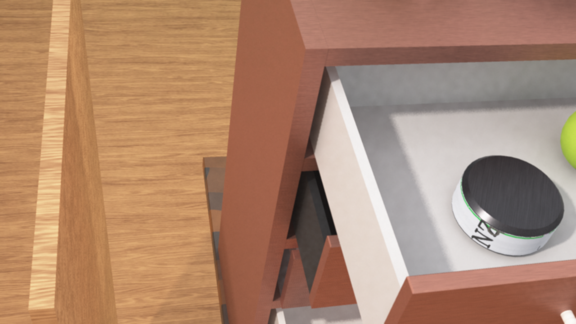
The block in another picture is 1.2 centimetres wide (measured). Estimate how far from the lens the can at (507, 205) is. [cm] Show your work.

Physical size ~ 8.2 cm
Edges: (459, 181), (555, 229)
Size in pixels = sqrt((555 - 459)**2 + (229 - 181)**2) = 107 px
Focal length ~ 680 px
Depth = focal length * physical size / size in pixels = 680 * 8.2 / 107 = 52.1 cm
